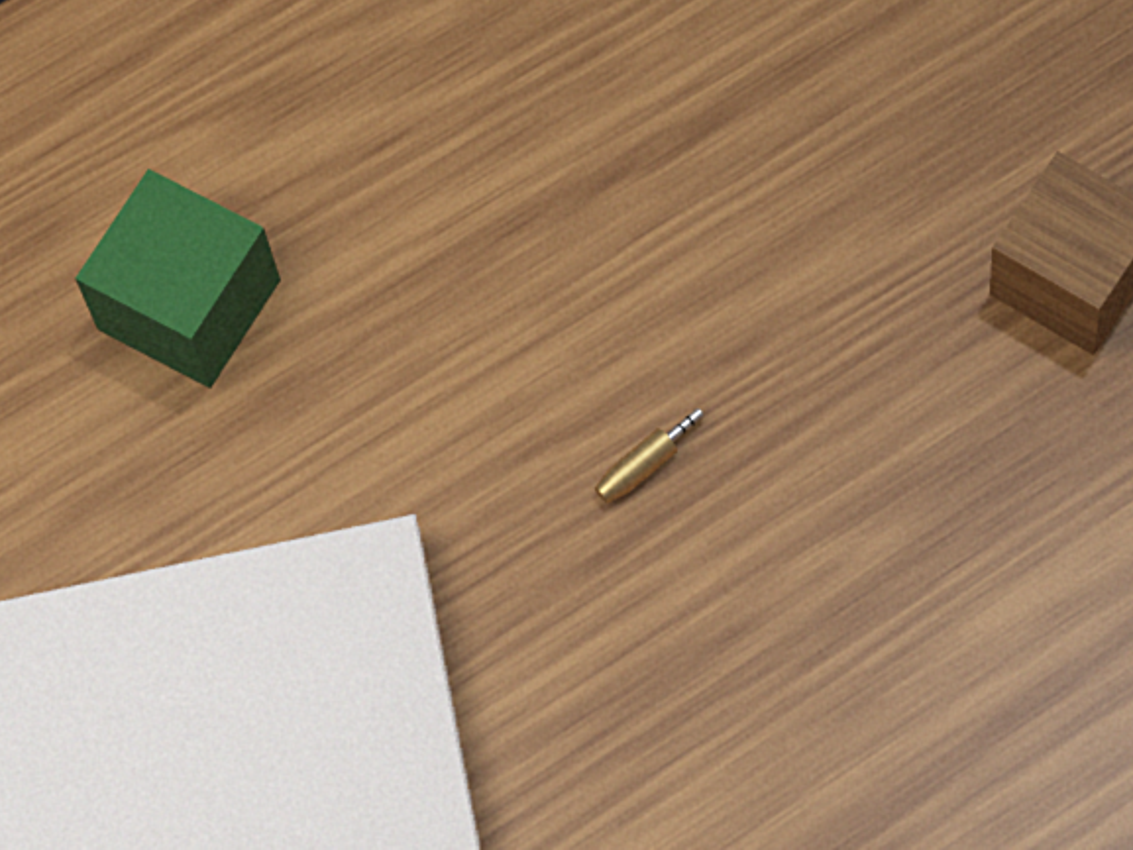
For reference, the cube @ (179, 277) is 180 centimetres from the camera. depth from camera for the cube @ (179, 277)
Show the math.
Distance ≈ 180.0 cm, as given
There's nothing to calculate: the depth is 180.0 cm.
